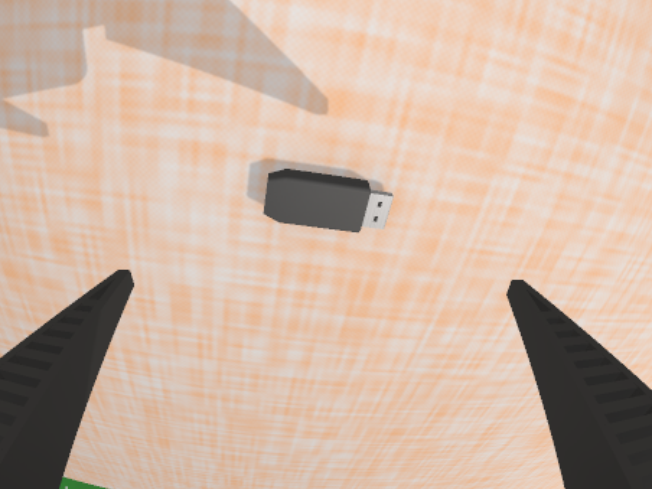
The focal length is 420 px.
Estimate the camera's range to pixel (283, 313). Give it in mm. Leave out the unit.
186
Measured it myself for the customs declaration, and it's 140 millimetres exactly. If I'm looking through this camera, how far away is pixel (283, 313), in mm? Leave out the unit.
140
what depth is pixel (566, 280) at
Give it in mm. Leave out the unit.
140
